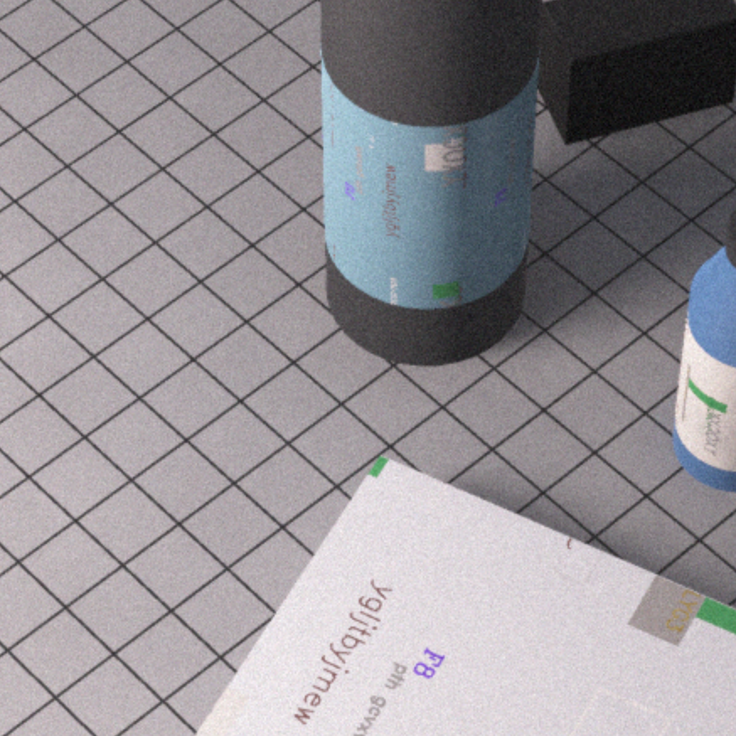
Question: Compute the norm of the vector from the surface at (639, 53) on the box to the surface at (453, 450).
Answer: 0.21 metres

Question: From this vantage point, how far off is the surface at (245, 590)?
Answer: 1.36 metres

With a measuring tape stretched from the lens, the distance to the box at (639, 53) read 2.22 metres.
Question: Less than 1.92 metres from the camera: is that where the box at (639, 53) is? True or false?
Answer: False

